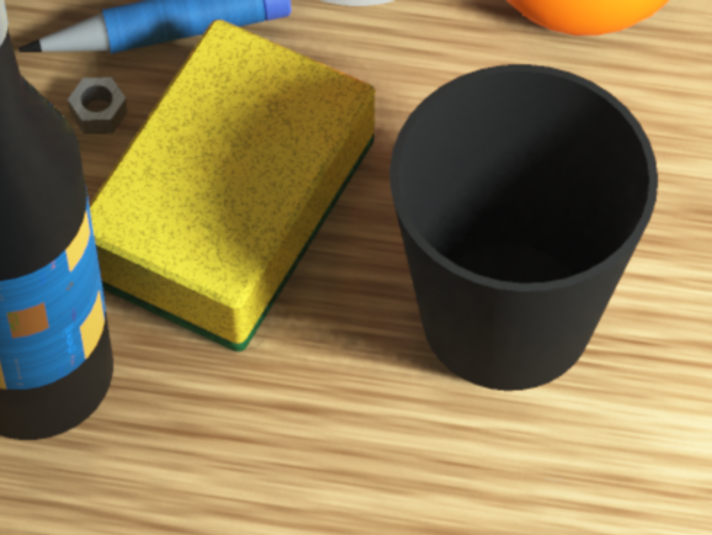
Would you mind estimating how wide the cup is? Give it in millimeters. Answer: 86
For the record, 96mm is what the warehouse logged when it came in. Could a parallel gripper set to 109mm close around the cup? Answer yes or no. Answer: yes
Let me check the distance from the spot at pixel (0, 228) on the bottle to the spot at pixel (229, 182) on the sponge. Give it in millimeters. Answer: 168
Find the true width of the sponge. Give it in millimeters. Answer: 84
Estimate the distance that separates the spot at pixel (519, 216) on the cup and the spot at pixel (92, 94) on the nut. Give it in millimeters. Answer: 193
